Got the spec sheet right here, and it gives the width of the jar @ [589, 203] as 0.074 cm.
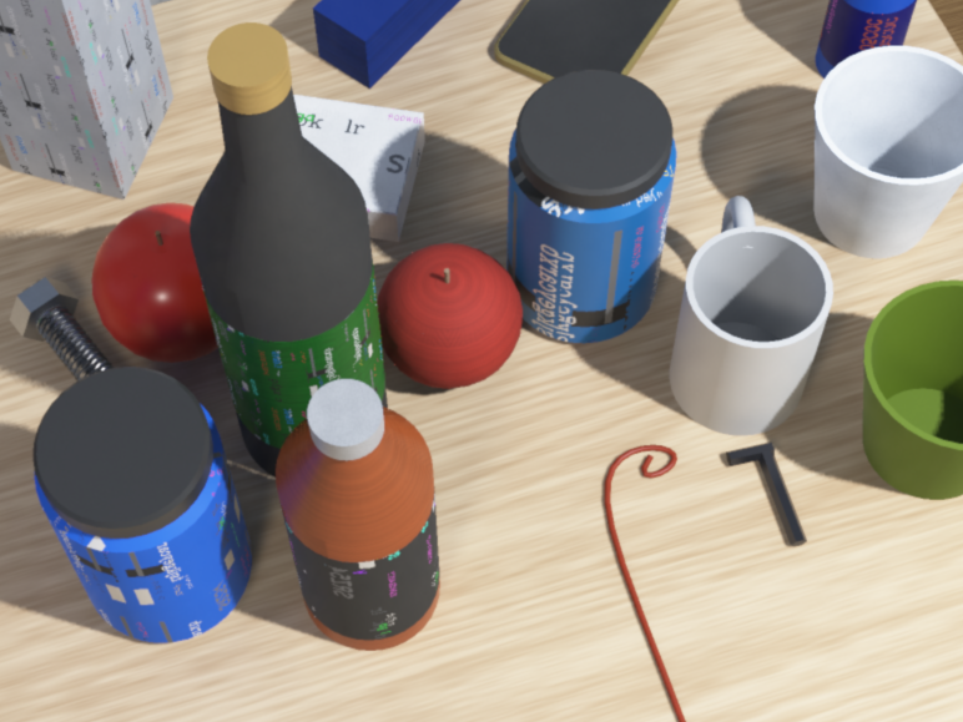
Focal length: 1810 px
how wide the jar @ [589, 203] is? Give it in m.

About 0.074 m, going by the photo. Is 0.074 cm a typo?

